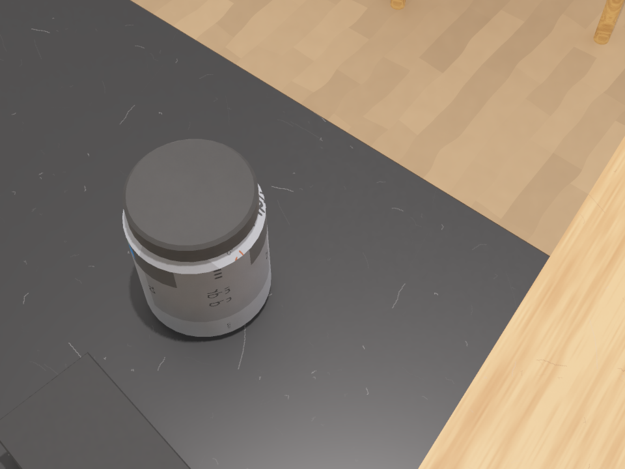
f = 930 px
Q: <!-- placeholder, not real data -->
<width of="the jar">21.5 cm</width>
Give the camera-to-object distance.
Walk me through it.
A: Physical size ≈ 7.3 cm
Endpoints: (133, 258), (265, 216)
Size in pixels = √((265 − 133)² + (258 − 216)²) = 139 px
Distance from the camera = focal length × physical size / size in pixels = 930 × 7.3 / 139 = 48.8 cm
